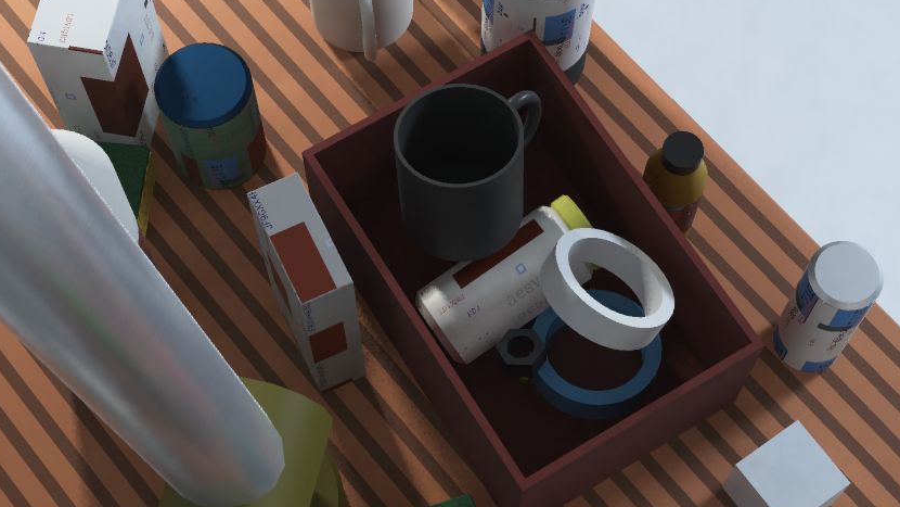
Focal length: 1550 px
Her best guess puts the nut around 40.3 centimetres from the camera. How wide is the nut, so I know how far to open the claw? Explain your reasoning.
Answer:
Distance ≈ 113.6 cm
Edge pixels: (497, 353), (545, 353)
Apparent size = 545 - 497 = 48 px
Real size = distance × apparent size / focal length = 113.6 × 48 / 1550 = 3.5 cm
